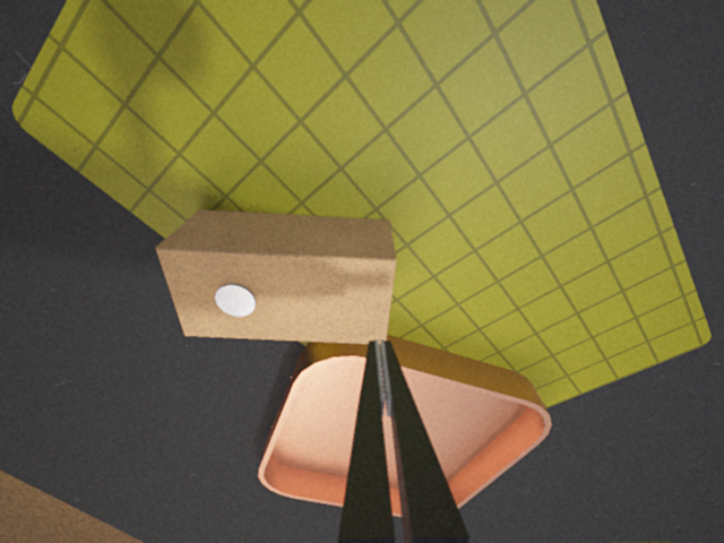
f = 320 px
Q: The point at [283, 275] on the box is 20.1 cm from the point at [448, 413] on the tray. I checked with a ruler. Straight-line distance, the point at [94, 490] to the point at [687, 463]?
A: 61.7 cm
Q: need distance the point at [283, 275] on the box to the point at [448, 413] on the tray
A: 20.1 cm
